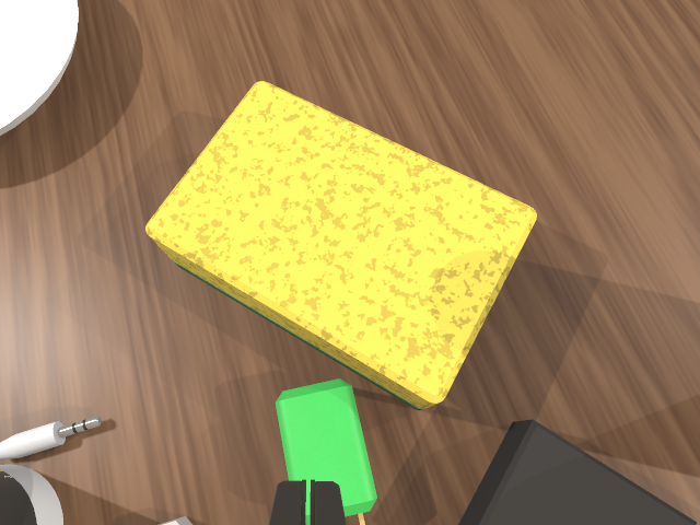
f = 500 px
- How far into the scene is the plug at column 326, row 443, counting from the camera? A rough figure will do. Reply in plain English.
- Close to 6 inches.
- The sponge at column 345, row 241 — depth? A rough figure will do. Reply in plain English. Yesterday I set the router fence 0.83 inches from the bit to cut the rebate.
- The camera is 6 inches from the sponge at column 345, row 241.
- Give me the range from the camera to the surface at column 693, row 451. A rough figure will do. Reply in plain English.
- The depth is 7 inches.
